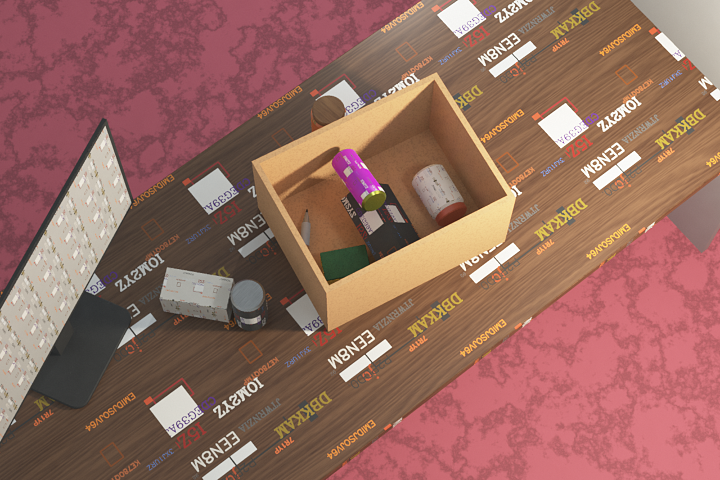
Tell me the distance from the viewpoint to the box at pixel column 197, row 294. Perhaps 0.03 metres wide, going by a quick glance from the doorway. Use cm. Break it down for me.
Actual size ≈ 8.7 cm
Endpoints: (193, 315), (201, 273)
Size in pixels = √((201 - 193)² + (315 - 273)²) = 43 px
Focal length ≈ 1510 px
Distance = focal length · actual size / size in pixels = 1510 · 8.7 / 43 = 305.5 cm
